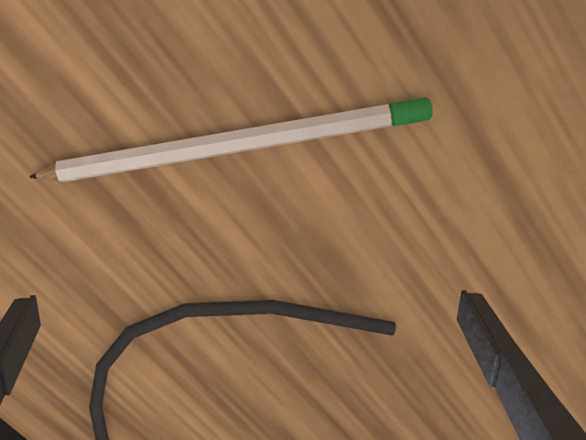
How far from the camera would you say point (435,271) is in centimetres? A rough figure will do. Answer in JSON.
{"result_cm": 24}
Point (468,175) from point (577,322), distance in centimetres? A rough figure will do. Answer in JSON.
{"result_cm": 8}
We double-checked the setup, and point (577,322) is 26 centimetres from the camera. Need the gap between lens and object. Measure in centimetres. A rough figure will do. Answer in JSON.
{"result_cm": 26}
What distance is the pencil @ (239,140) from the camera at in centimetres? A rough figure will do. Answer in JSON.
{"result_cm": 21}
